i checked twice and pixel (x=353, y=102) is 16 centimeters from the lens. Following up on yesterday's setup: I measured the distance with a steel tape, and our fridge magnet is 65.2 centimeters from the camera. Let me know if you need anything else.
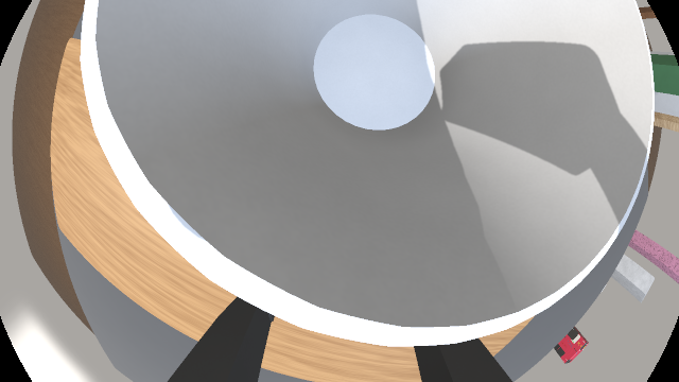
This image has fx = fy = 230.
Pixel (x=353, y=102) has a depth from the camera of 16 centimeters.
